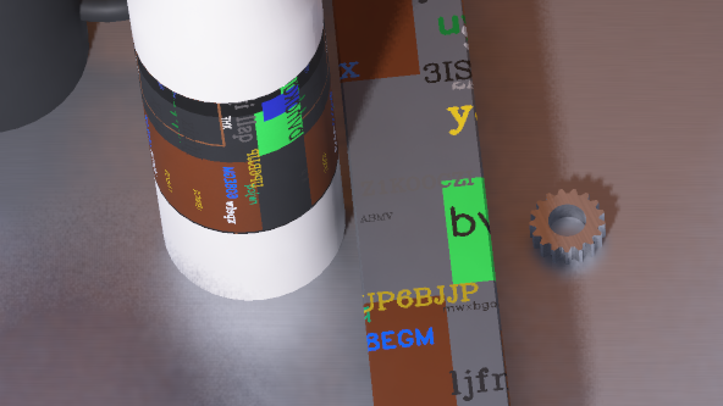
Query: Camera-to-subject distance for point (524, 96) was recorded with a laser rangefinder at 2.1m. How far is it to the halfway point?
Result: 1.05m
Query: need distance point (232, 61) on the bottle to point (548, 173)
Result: 0.17m
